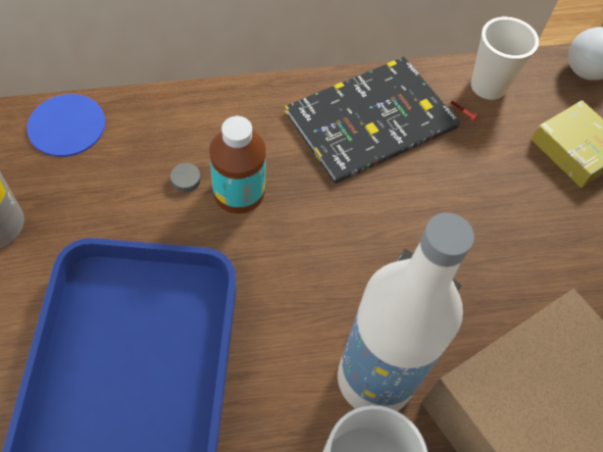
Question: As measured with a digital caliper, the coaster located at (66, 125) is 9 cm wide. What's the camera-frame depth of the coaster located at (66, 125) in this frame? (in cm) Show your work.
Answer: Real size = 9.0 cm (from the question)
Opposite edges: (27, 125), (104, 125)
Apparent size = 104 − 27 = 77 px
Focal length ≈ 690 px
Distance = focal length × real size / apparent size = 690 × 9.0 / 77 = 80.6 cm
